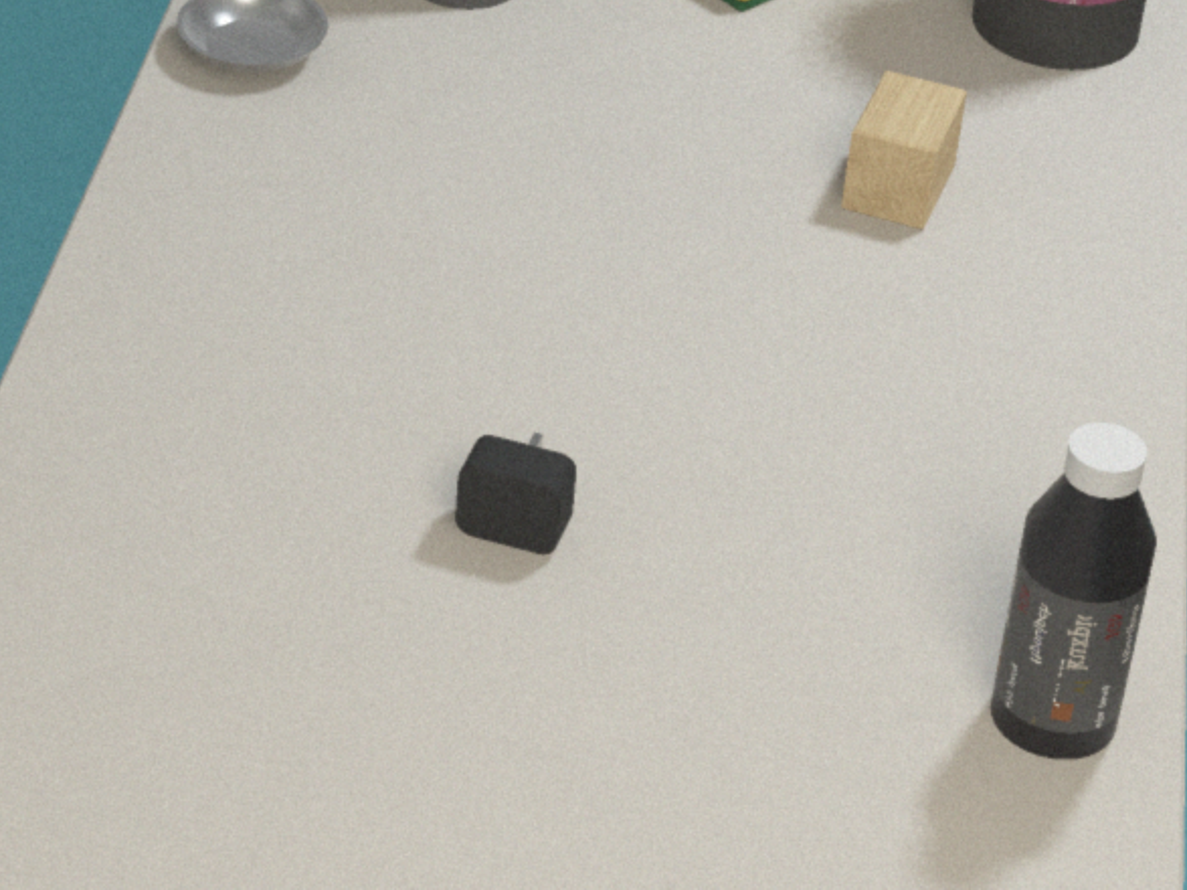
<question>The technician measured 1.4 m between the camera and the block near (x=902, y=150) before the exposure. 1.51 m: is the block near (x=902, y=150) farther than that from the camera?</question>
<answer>No</answer>
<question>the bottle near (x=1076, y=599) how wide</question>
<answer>0.04 m</answer>
